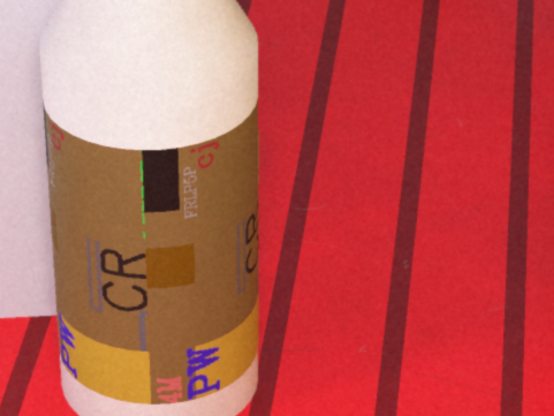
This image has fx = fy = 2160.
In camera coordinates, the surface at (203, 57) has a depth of 0.655 m.
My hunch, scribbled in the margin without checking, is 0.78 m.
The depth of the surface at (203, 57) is 0.655 m.
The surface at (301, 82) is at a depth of 0.925 m.
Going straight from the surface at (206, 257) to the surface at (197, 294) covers 0.014 m.
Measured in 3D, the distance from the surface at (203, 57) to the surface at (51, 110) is 0.054 m.
